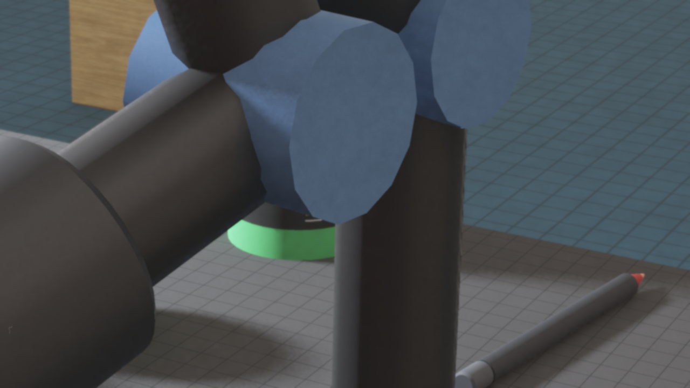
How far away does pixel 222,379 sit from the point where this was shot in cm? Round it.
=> 74 cm.
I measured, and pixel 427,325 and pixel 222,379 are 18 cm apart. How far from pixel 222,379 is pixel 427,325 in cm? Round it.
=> 18 cm.
